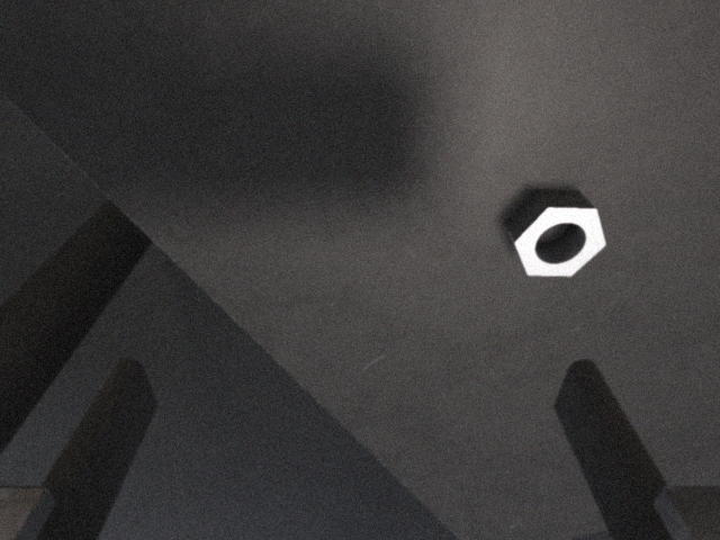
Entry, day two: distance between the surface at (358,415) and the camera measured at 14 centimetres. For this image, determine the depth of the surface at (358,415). 14 centimetres
